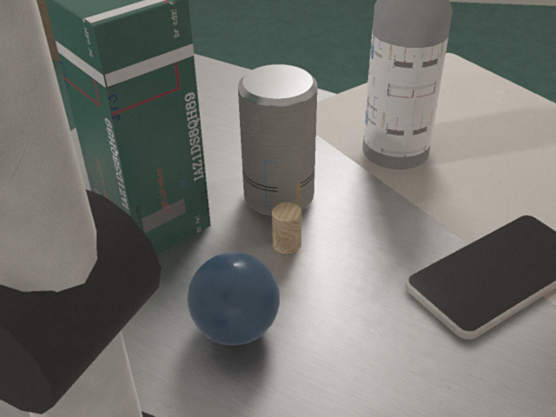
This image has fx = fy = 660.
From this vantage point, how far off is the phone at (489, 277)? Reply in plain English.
Around 523 mm.
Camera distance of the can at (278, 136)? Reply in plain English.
Estimated at 538 mm.
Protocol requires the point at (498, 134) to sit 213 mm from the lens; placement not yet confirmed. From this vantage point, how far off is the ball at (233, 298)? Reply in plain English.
442 mm.
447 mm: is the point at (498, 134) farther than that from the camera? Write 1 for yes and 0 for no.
1
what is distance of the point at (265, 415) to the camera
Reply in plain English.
Estimated at 438 mm.
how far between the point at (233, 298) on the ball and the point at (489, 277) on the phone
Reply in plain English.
I'd say 215 mm.
